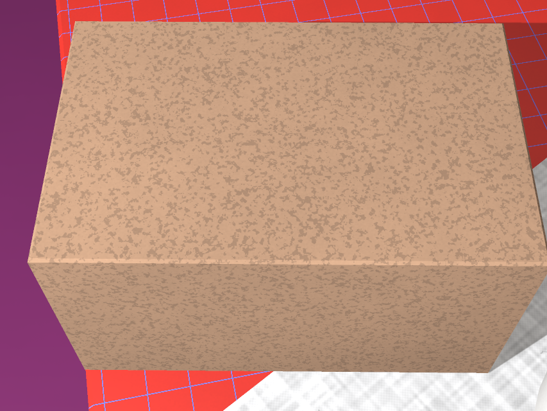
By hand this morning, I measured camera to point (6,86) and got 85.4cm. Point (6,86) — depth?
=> 85.4cm
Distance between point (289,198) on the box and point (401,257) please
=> 2.5cm
